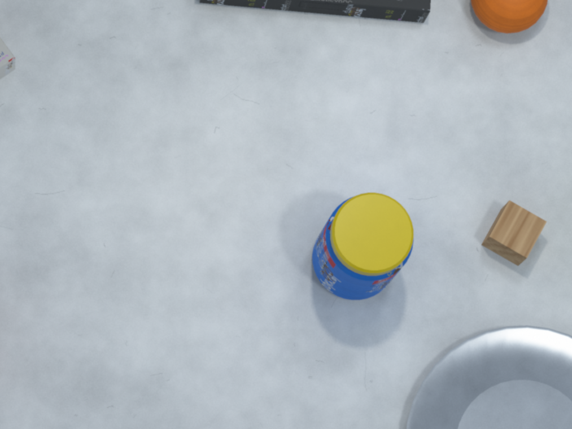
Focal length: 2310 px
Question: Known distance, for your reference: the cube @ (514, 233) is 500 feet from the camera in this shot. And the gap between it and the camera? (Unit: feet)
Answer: I think there's been a mix-up: it looks like 6.3 feet, not 500 feet.

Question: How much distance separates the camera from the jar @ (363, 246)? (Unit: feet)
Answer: Around 5.9 feet

